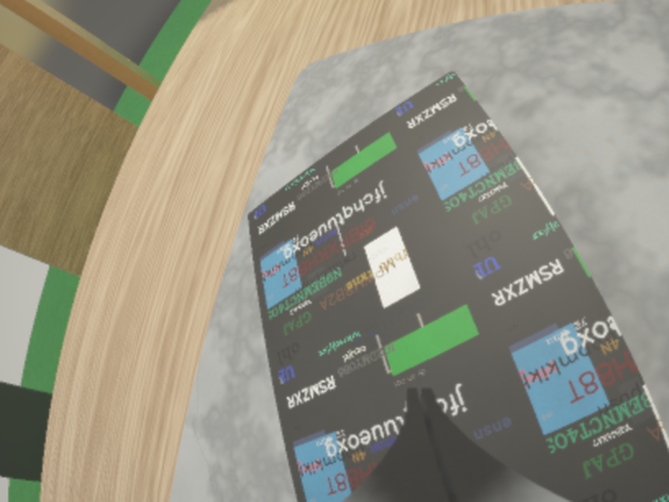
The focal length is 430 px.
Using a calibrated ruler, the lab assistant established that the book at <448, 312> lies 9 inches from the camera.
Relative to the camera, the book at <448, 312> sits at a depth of 9 inches.
